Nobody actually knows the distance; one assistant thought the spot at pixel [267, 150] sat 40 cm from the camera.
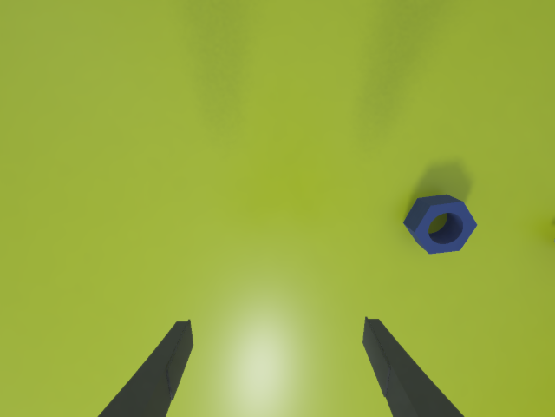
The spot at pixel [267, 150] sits 20.1 cm from the camera.
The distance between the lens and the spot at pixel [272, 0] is 17.2 cm.
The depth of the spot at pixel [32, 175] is 21.2 cm.
